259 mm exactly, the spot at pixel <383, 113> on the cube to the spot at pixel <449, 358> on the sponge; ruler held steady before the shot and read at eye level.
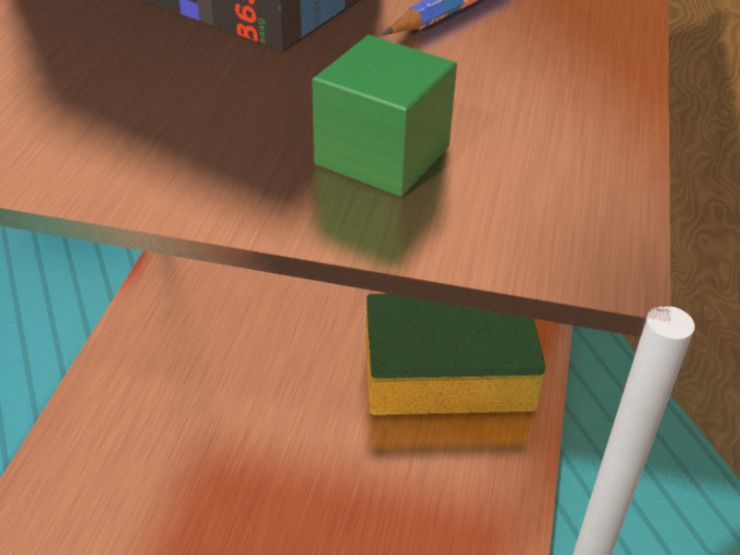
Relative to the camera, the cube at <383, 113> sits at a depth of 236 mm.
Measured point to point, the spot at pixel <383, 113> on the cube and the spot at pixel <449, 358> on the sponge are 259 mm apart.
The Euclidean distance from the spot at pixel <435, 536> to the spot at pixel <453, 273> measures 248 mm.
